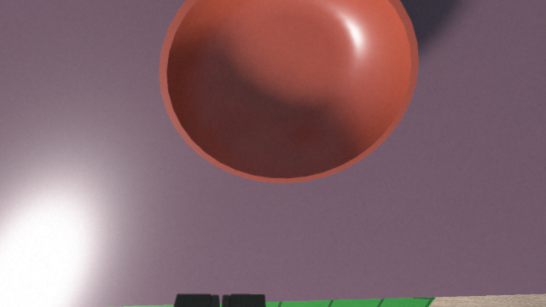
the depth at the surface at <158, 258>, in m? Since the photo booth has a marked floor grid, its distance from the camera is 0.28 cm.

Roughly 0.284 m. The 0.28 cm figure must have the wrong number or unit.

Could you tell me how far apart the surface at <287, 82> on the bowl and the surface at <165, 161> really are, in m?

About 0.082 m

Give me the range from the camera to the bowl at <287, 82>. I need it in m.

About 0.204 m

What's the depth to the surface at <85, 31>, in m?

About 0.188 m

